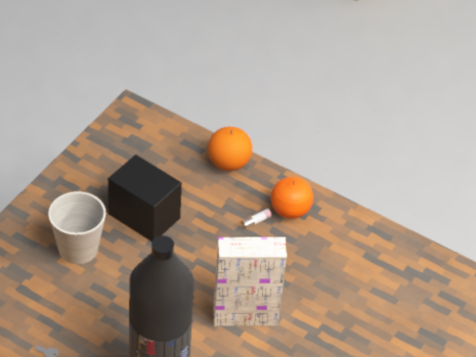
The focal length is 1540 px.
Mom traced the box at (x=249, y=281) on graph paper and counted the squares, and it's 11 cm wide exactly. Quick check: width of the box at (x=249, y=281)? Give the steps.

Real span = 11.0 cm (from the question)
Answer: 11.0 cm
